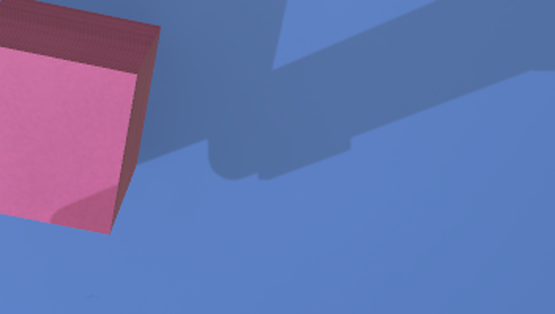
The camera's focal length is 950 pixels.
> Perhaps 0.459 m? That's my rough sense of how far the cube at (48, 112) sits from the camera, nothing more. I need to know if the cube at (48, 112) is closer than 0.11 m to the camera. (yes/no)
No.
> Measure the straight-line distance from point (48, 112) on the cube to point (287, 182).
0.055 m.
